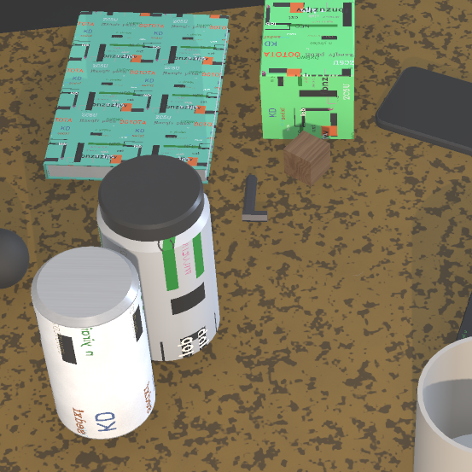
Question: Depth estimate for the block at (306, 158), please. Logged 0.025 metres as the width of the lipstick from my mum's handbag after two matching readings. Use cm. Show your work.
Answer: Real size ≈ 3.7 cm
Edge pixels: (285, 147), (328, 169)
Size in the image = √((328 - 285)² + (169 - 147)²) = 48 px
Focal length ≈ 1650 px
Depth = focal length · real size / size in the image = 1650 · 3.7 / 48 = 127.2 cm
